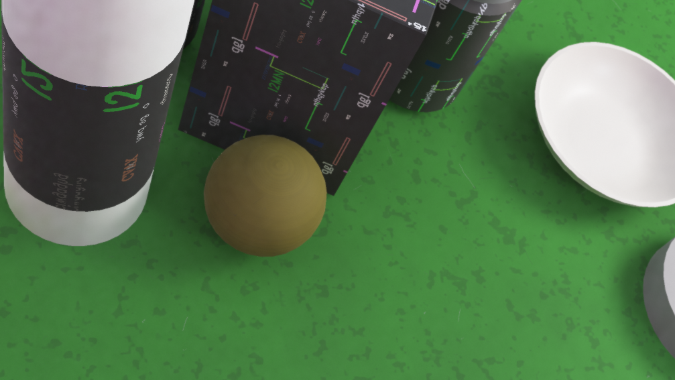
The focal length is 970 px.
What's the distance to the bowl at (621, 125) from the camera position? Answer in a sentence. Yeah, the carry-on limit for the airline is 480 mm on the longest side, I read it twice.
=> The bowl at (621, 125) is at a depth of 674 mm.
